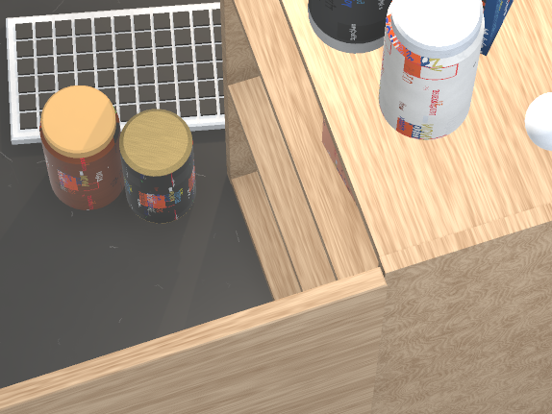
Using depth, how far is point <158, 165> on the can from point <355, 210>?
38 cm
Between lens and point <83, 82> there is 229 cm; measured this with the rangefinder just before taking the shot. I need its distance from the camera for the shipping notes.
229 cm
